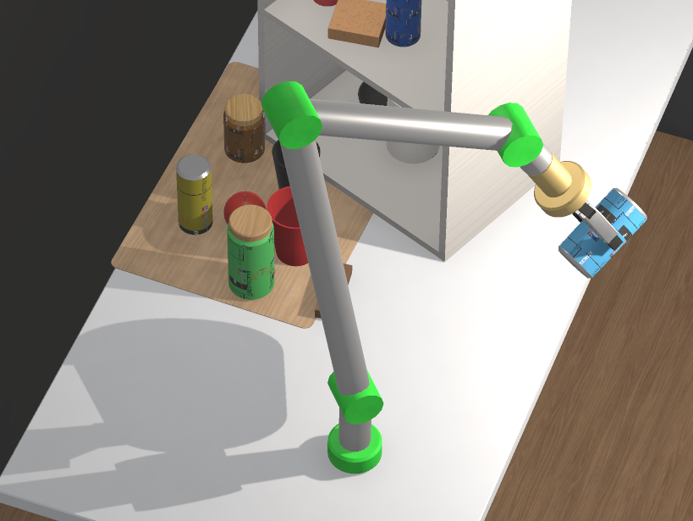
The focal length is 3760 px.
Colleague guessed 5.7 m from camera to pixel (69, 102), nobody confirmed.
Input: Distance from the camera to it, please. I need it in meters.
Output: 6.34 meters
